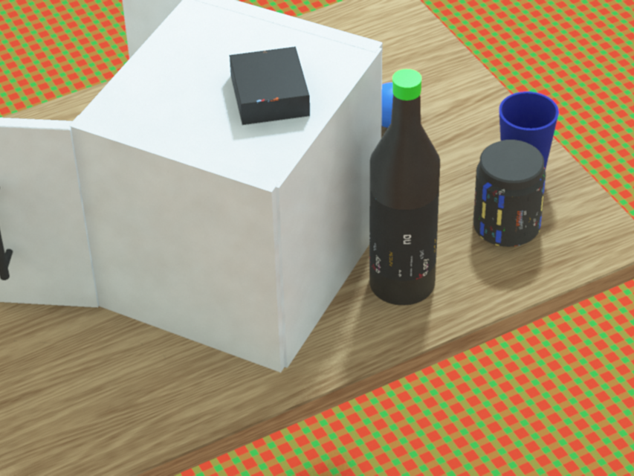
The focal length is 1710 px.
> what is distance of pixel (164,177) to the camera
5.7 feet
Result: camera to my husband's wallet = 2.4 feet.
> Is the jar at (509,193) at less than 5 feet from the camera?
no
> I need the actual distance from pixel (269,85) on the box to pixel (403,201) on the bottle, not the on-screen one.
0.6 feet
